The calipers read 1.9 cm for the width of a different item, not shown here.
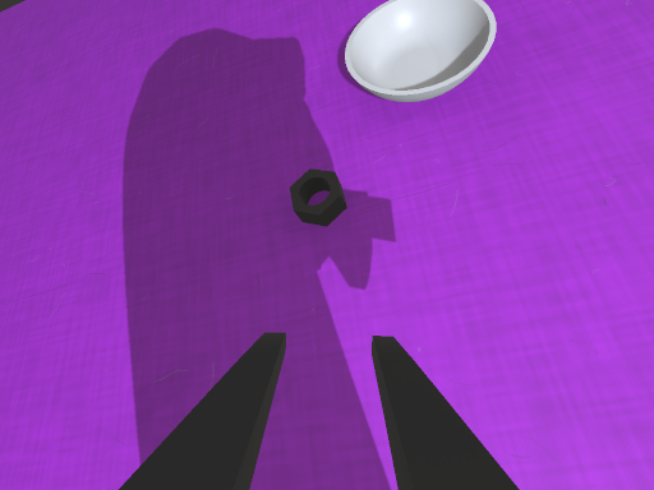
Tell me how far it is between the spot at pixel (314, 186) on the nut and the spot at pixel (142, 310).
12 cm.

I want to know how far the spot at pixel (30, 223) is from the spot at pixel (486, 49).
31.8 cm.

